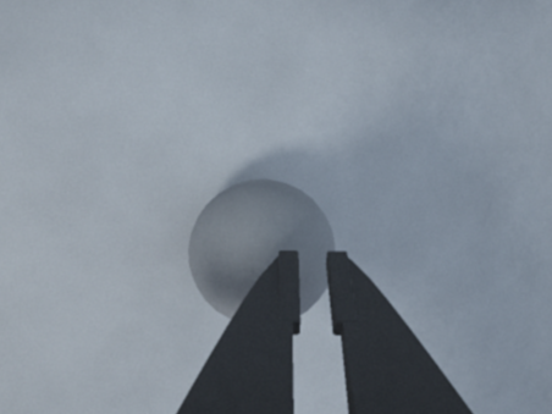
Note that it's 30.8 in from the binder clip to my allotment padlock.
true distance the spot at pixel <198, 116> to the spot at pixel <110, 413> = 6.3 in.
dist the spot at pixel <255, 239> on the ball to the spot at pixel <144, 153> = 3 in.
